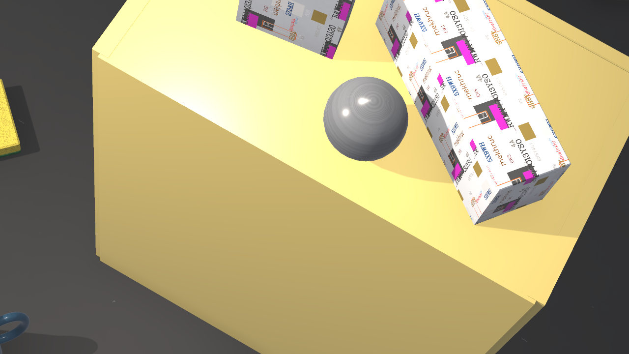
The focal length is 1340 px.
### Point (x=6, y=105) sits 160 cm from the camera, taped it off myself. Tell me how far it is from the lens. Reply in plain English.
I'll go with the given 160 cm.

